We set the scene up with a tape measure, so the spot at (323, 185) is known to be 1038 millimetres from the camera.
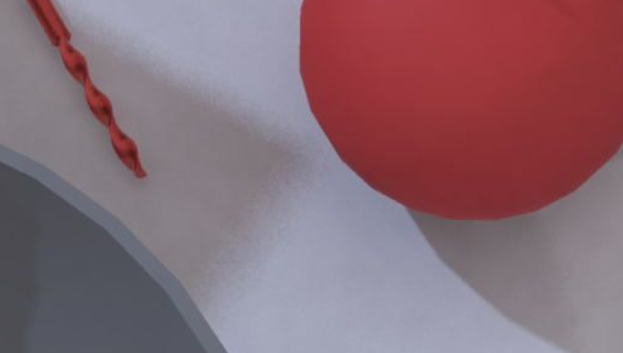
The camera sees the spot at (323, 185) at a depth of 1038 millimetres.
